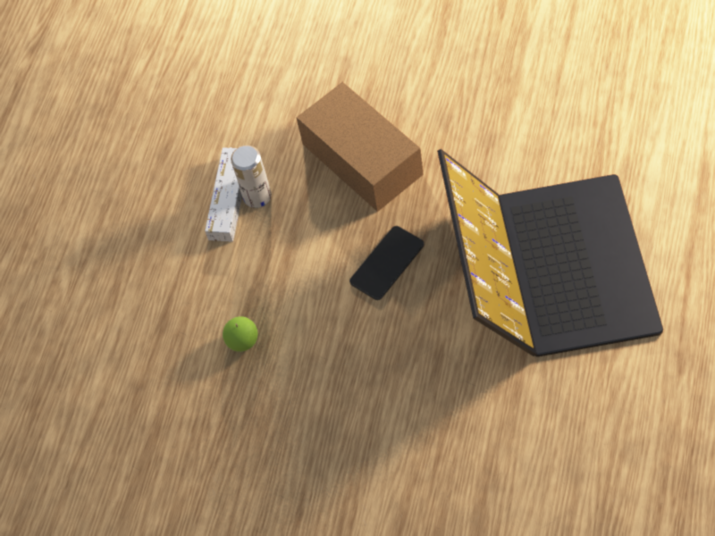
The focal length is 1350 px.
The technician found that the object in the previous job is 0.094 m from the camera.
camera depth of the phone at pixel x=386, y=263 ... 2.4 m
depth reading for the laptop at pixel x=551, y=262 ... 2.36 m
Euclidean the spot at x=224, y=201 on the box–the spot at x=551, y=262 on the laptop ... 0.6 m
